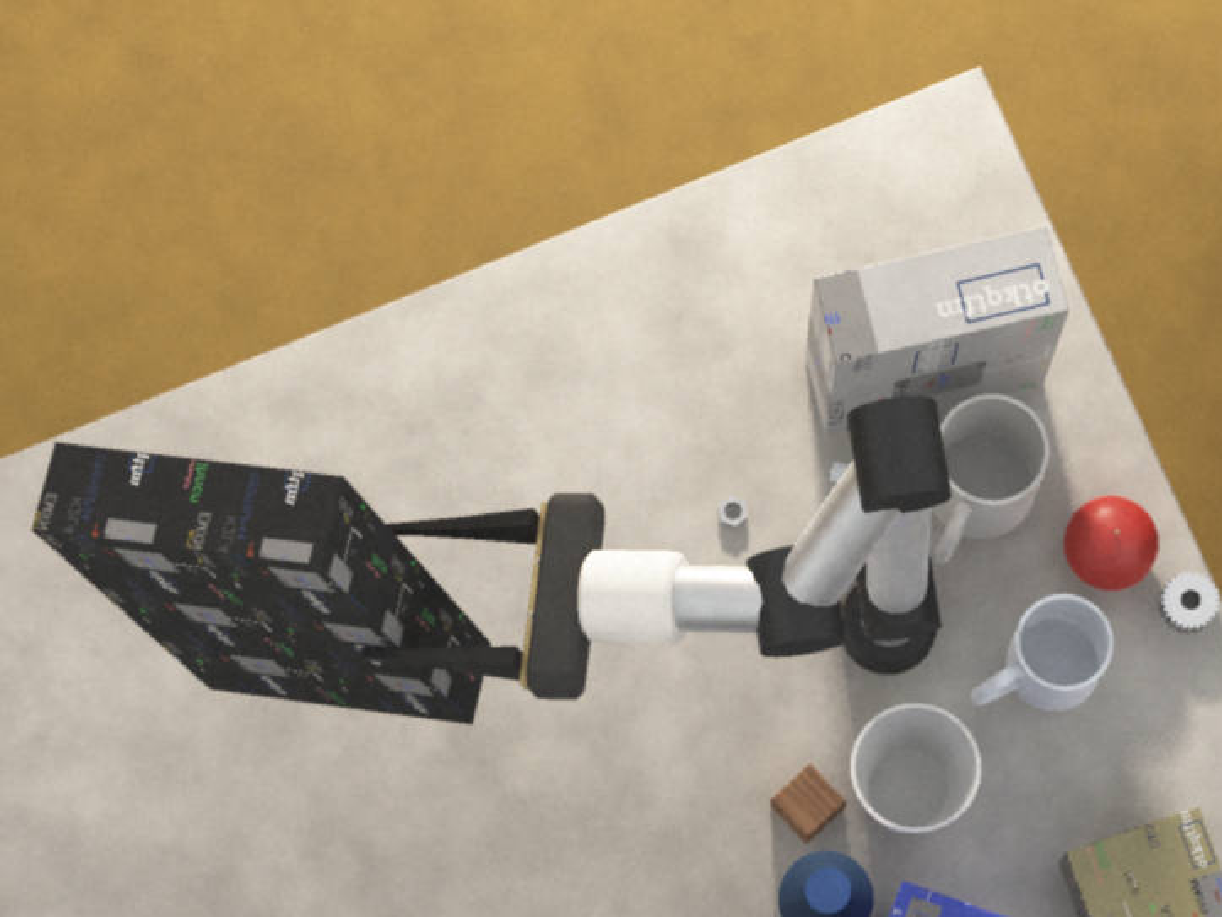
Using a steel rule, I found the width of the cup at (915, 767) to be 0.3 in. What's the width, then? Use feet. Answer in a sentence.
I think there's been a mix-up: it looks like 0.3 feet, not 0.3 in.
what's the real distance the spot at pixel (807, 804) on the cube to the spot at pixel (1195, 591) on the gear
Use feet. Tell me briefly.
About 1 foot apart.
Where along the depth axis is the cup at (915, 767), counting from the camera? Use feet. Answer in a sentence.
It's about 9.2 feet away.
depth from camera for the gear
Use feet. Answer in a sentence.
The gear sits about 9.2 feet away.
